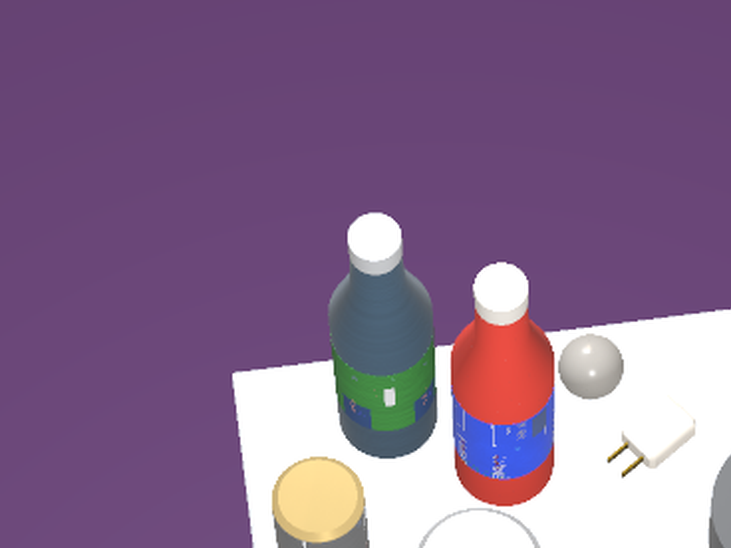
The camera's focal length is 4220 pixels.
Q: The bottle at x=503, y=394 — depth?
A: About 239 centimetres from the camera.
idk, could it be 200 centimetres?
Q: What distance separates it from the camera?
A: 239 centimetres or so.
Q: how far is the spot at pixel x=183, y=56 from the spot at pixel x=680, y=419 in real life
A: I'd say 123 centimetres.
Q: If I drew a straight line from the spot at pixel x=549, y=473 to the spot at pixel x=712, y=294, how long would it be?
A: They're about 105 centimetres apart.
